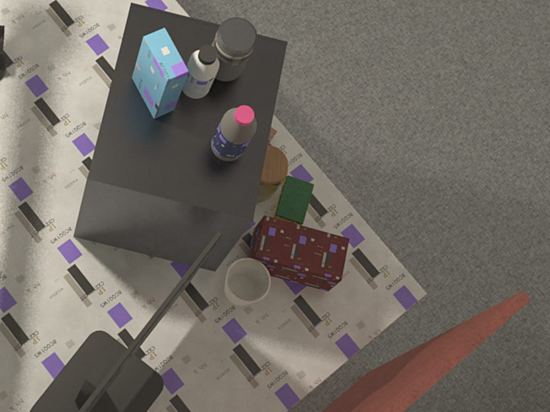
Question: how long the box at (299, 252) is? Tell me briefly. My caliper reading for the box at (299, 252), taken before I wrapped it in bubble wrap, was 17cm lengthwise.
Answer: The longest visible dimension of the box at (299, 252) is 17cm.

